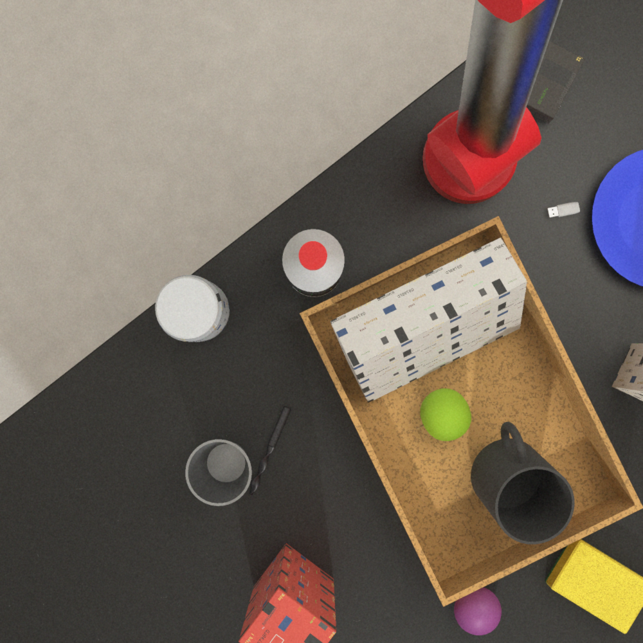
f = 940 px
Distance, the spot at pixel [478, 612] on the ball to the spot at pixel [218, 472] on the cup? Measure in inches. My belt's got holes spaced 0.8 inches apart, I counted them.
Somewhere around 14 inches.
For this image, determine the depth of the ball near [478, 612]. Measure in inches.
Around 43.7 inches.
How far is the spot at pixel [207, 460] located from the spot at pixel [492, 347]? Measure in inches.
About 15 inches.
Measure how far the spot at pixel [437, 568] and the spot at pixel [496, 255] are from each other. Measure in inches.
Estimated: 16 inches.
